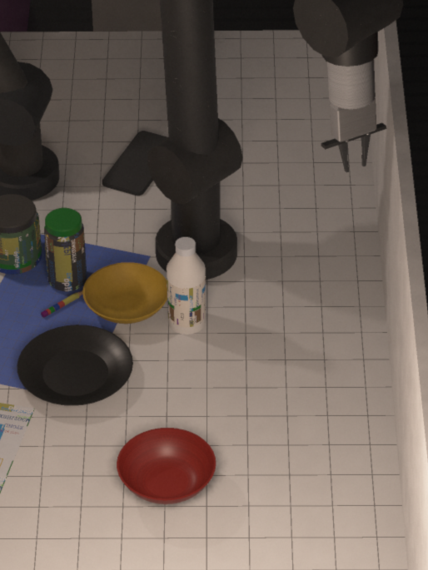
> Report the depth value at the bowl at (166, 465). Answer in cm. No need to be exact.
308 cm
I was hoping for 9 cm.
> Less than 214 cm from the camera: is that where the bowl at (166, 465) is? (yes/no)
No
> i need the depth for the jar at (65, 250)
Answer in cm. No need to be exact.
330 cm
